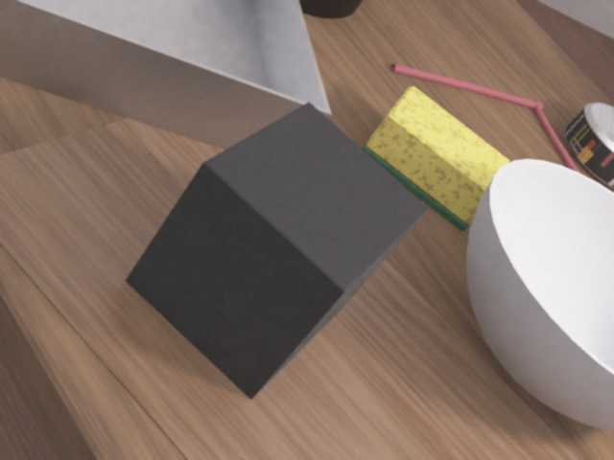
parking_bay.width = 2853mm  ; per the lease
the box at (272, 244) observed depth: 442mm
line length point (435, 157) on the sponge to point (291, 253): 259mm
